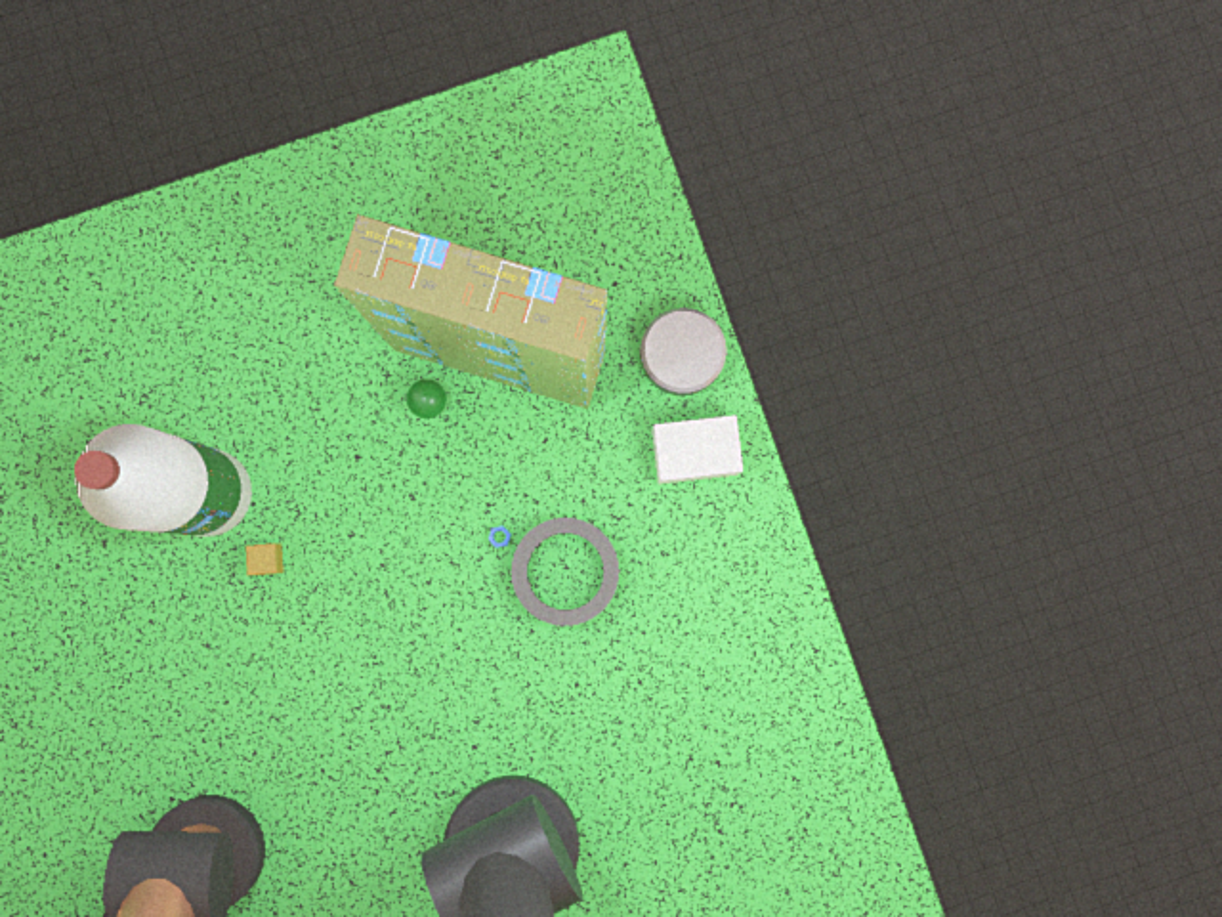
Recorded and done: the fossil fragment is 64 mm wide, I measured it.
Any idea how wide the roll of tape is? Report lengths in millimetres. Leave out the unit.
103

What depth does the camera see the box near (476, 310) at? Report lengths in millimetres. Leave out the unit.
1063

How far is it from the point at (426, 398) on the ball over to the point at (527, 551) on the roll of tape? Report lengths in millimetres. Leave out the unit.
180

